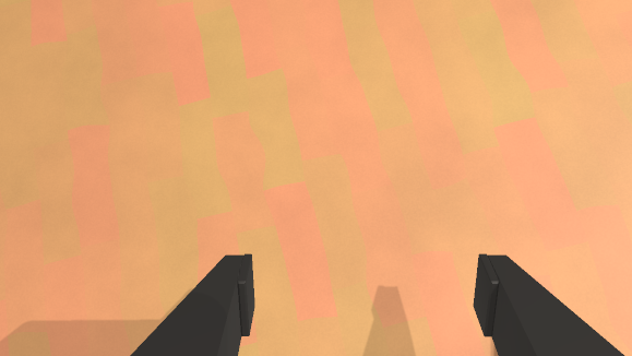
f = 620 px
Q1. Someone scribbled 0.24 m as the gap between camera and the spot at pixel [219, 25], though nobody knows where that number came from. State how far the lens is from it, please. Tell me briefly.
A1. Along the camera's viewing axis, the spot at pixel [219, 25] is 0.31 m out.

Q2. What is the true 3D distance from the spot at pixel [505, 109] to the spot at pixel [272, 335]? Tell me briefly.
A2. Going straight from the spot at pixel [505, 109] to the spot at pixel [272, 335] covers 0.14 m.

